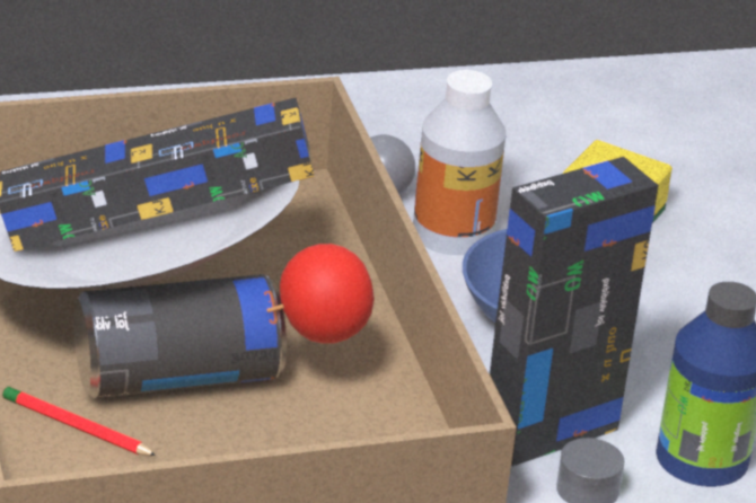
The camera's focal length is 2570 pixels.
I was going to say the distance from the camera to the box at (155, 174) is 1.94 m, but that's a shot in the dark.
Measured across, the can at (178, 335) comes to 0.07 m.
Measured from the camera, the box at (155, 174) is 1.6 m away.
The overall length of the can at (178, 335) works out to 0.13 m.
